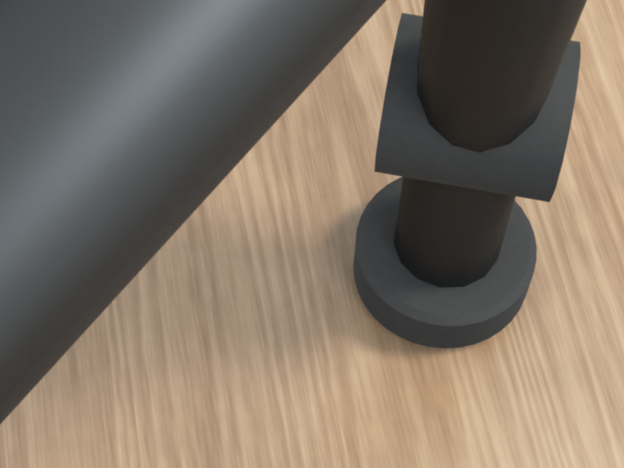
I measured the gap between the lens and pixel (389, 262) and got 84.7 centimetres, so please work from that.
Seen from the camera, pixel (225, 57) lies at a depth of 26.9 centimetres.
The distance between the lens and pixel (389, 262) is 84.7 centimetres.
